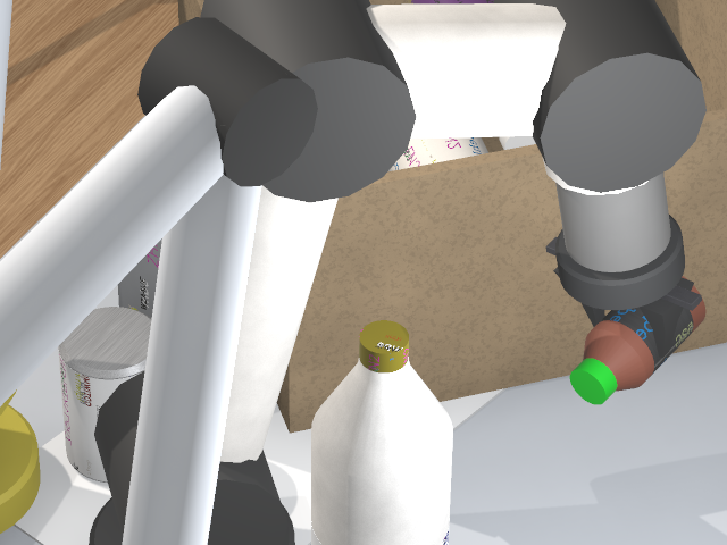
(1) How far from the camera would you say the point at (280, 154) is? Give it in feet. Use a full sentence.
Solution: The depth at the point at (280, 154) is 4.9 feet.
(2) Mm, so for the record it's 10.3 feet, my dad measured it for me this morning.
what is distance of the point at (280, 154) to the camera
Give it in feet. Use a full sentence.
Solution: The range from the camera to the point at (280, 154) is 10.3 feet.
